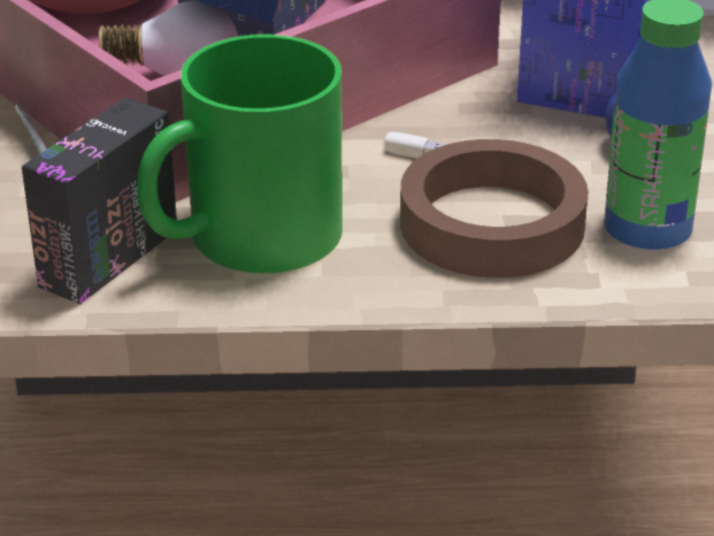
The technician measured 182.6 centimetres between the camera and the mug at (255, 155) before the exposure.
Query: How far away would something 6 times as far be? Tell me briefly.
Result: That would be 1095.6 centimetres.
